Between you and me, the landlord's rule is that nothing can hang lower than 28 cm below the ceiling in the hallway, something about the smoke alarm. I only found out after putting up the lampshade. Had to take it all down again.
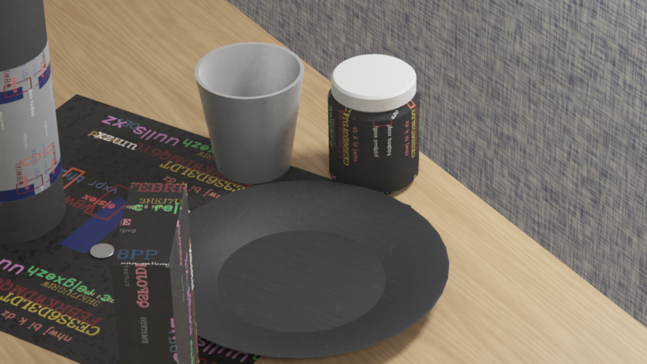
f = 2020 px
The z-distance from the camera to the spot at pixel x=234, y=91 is 165 cm.
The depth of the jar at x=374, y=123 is 157 cm.
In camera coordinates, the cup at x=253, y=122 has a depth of 159 cm.
